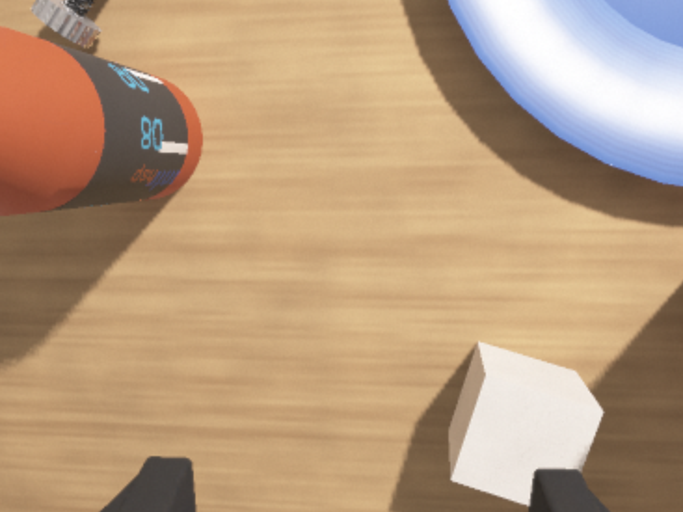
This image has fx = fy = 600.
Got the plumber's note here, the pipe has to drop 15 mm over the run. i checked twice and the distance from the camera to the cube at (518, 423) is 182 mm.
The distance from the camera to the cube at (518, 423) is 182 mm.
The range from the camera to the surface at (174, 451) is 242 mm.
